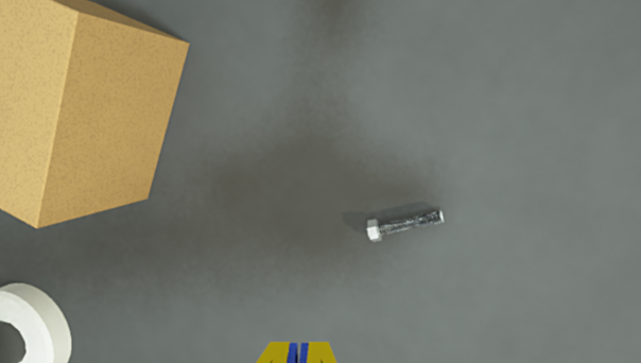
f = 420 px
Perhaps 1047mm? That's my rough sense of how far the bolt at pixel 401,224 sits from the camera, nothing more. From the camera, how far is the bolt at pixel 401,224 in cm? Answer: 25.5
